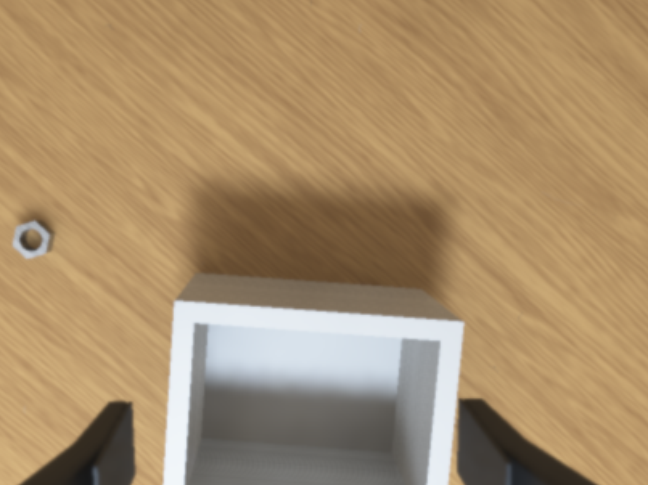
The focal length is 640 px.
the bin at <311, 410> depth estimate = 311 millimeters
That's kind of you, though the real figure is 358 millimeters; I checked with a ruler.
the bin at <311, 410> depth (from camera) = 358 millimeters
